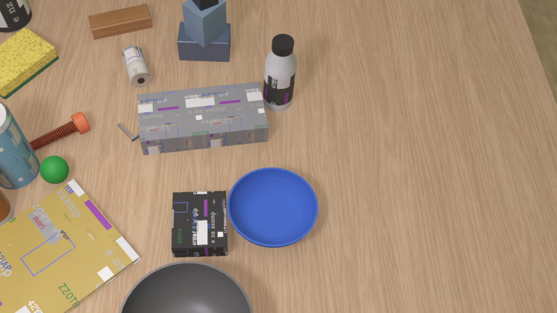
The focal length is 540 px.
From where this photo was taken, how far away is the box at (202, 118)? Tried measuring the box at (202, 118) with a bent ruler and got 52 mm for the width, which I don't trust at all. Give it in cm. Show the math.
Physical span ≈ 9.4 cm
Edges: (199, 87), (205, 148)
Apparent span = √((205 - 199)² + (148 - 87)²) = 61 px
Distance = focal length × physical span / apparent span = 540 × 9.4 / 61 = 83.2 cm
